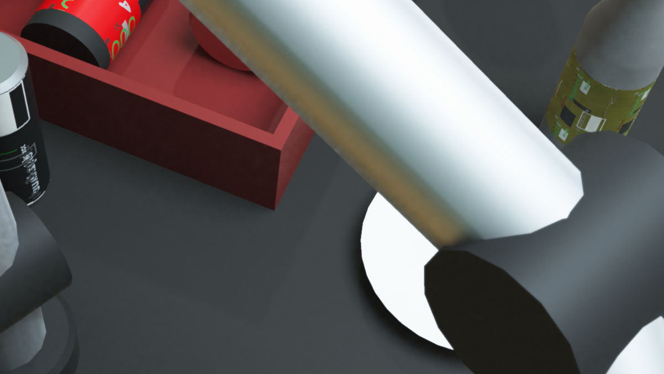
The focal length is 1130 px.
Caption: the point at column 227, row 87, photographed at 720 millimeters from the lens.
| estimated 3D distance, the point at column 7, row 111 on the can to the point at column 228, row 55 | 174 millimeters. |
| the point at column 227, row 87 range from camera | 720 millimeters. |
